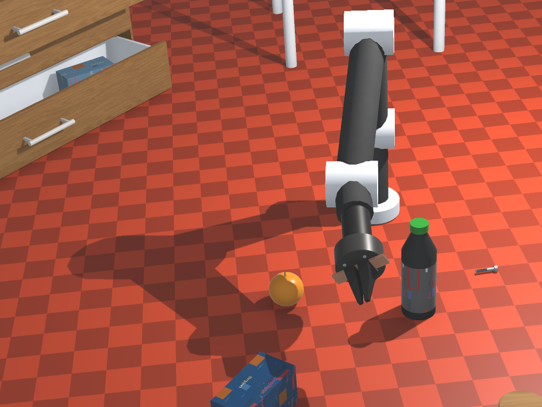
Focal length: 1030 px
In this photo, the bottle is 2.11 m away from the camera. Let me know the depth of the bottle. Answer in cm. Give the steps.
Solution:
Depth = 211.0 cm, as given
No estimate is needed, so the answer is 211.0 cm.
